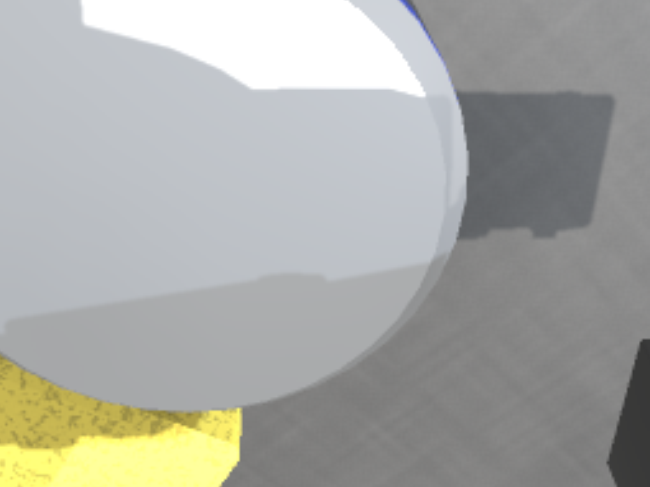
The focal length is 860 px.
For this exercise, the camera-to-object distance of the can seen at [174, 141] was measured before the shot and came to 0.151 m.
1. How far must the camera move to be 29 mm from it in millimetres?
122 mm.
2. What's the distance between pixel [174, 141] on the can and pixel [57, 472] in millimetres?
About 95 mm.
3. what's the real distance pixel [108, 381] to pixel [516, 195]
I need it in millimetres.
About 107 mm.
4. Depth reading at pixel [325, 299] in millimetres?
About 172 mm.
